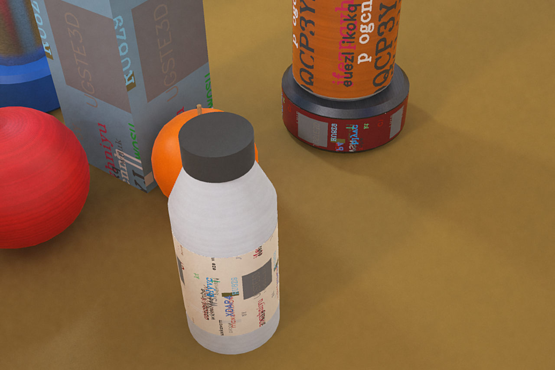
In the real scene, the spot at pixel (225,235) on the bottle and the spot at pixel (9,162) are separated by 13.2 cm, point to point.
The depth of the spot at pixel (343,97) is 41.6 cm.
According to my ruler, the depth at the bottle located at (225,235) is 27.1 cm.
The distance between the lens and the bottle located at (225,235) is 27.1 cm.
